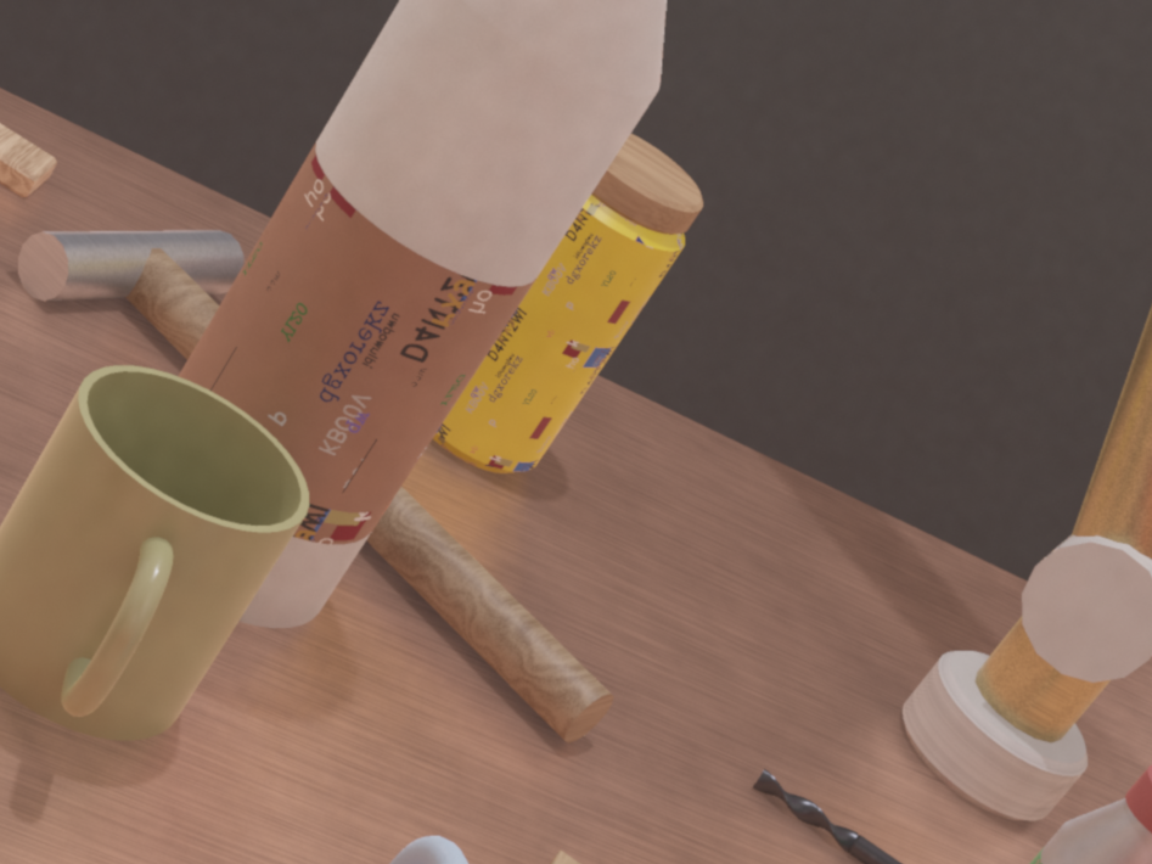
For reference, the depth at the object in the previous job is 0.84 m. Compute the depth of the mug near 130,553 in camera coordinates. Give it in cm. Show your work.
Real span ≈ 11.9 cm
Edge pixels: (41, 715), (222, 398)
Span in pixels = √((222 − 41)² + (715 − 398)²) = 365 px
Focal length ≈ 2670 px
Distance from the camera = focal length × real span ÷ span in pixels = 2670 × 11.9 ÷ 365 = 87.0 cm
